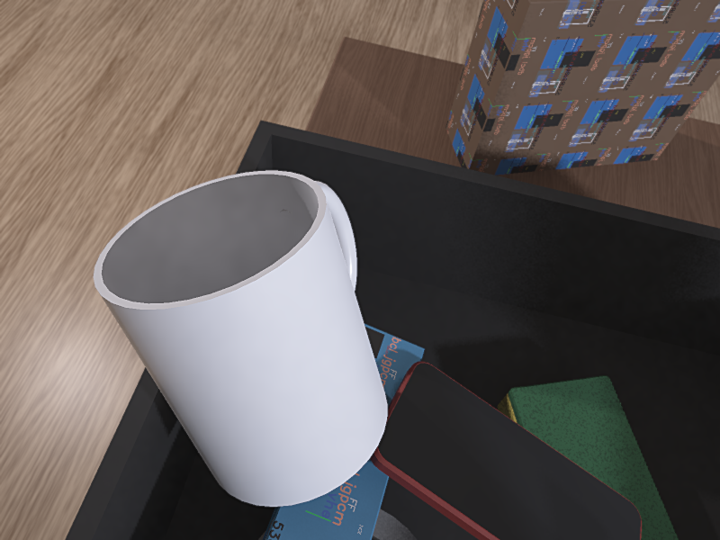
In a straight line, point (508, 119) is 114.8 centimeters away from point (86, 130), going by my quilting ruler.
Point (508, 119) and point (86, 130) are 114.8 centimeters apart.
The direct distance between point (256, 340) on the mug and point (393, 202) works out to 18.5 centimeters.
